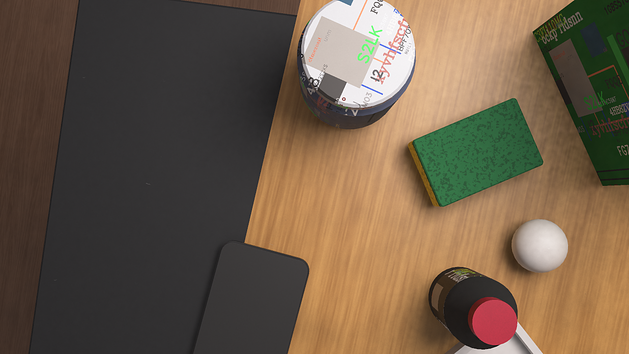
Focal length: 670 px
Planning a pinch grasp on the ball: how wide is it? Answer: about 0.042 metres
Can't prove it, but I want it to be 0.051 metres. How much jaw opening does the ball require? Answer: about 0.042 metres
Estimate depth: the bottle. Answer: about 0.452 metres
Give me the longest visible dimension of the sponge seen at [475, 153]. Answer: about 0.092 metres
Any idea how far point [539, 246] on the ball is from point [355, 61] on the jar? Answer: about 0.208 metres
